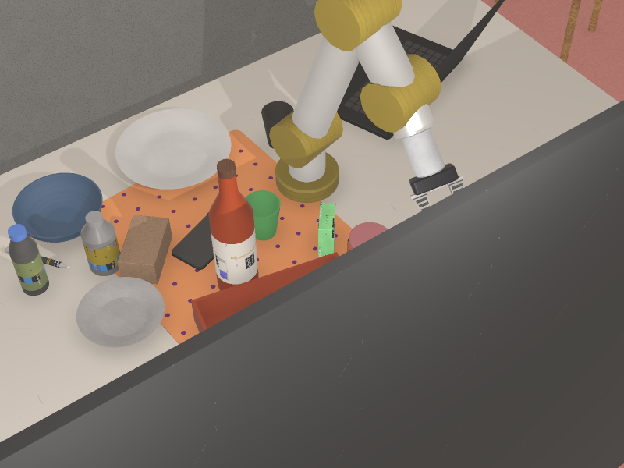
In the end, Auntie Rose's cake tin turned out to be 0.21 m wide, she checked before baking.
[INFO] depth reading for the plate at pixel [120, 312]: 1.8 m
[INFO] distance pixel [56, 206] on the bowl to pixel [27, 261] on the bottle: 0.23 m
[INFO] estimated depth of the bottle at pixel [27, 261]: 1.77 m
